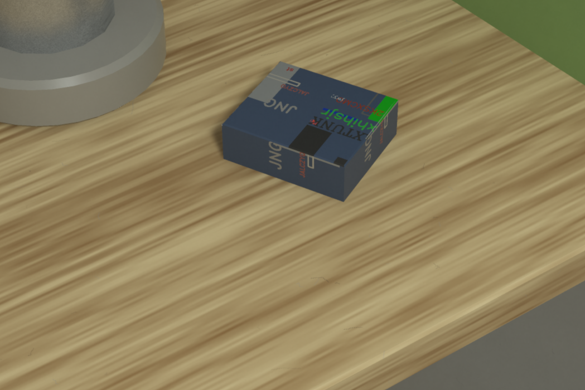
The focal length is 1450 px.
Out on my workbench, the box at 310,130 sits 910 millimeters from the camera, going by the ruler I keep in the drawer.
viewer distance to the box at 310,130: 910 millimeters
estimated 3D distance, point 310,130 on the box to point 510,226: 138 millimeters
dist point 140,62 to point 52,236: 148 millimeters
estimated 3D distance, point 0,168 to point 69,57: 88 millimeters
